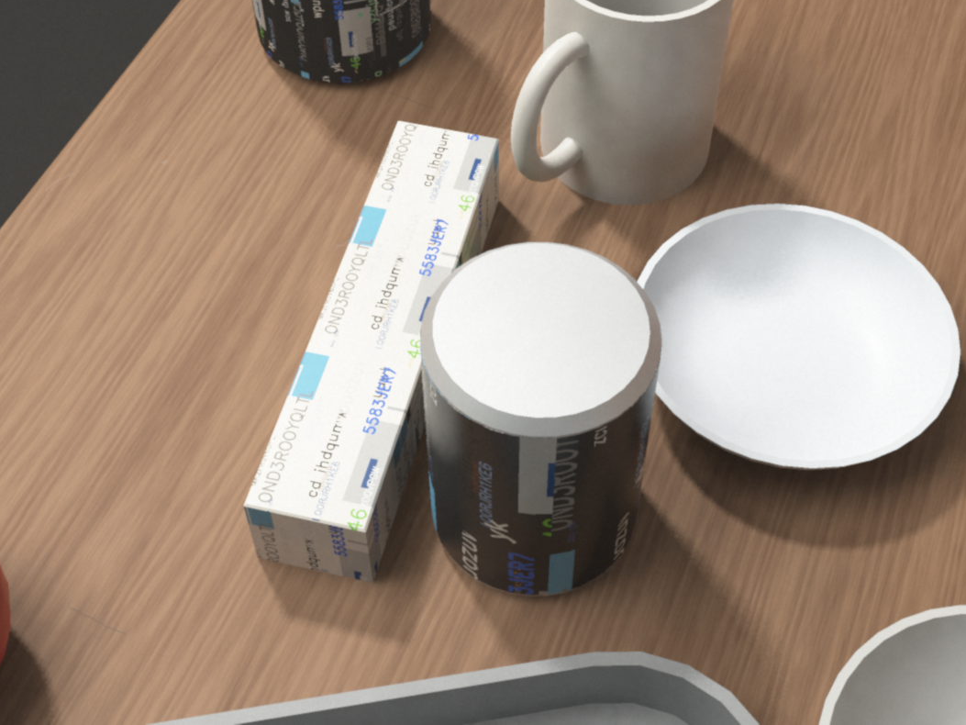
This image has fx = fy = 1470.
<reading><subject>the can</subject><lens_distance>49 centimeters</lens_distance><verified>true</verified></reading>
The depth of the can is 49 centimeters.
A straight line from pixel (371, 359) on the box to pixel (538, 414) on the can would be 13 centimeters long.
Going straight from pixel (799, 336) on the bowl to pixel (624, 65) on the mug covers 14 centimeters.
